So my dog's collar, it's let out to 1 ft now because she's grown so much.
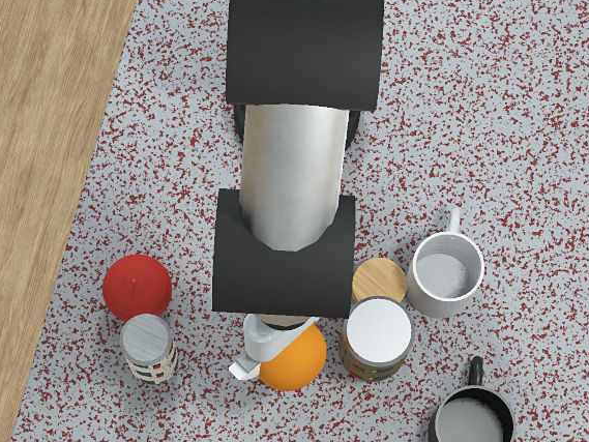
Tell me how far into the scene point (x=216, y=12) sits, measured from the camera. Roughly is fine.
Its depth is about 6 ft.
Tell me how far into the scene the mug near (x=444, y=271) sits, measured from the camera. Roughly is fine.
It's 6 ft away.
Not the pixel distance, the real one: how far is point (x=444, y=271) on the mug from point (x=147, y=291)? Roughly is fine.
Straight line: 1 ft.
